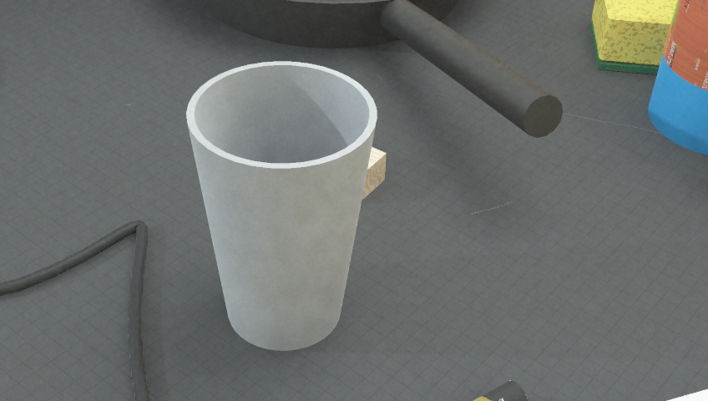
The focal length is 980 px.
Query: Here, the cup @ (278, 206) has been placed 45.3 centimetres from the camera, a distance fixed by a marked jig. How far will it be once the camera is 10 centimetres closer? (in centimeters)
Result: 35.3 centimetres
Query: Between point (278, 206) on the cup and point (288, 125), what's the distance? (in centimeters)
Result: 8.2 centimetres
